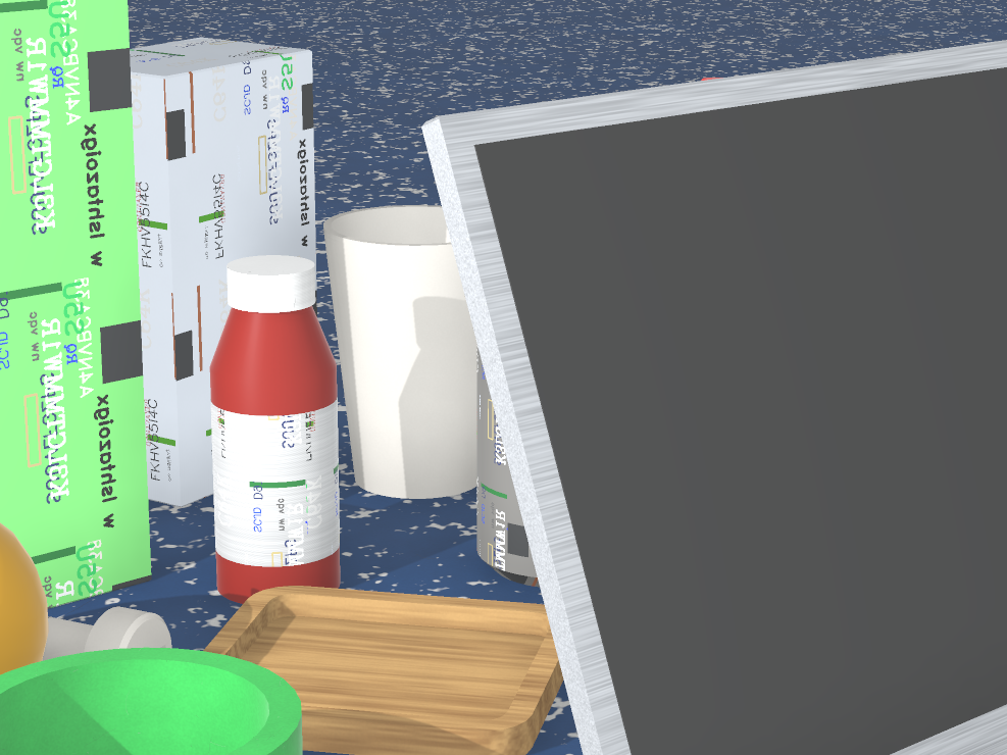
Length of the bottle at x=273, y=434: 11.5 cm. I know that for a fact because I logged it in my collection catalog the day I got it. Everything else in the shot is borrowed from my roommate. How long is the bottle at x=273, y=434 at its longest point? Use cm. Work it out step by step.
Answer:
Actual size ≈ 11.5 cm (from the question)
So the length is 11.5 cm.
